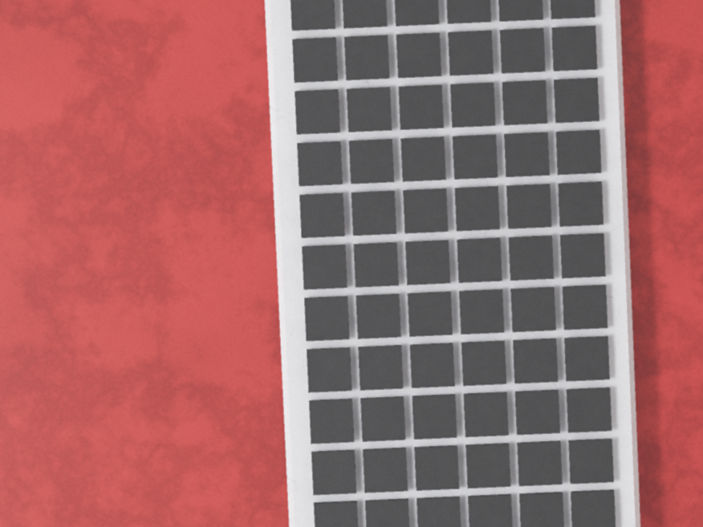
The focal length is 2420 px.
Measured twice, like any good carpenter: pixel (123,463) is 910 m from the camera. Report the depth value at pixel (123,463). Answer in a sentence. About 910 millimeters, going by the photo. Is 910 m a typo?
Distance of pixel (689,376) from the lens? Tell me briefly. Maybe 904 millimeters.
